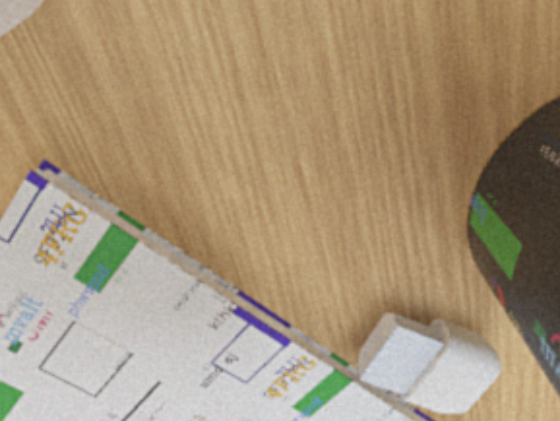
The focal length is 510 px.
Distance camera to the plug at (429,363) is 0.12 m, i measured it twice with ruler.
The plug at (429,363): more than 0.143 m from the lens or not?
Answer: No.
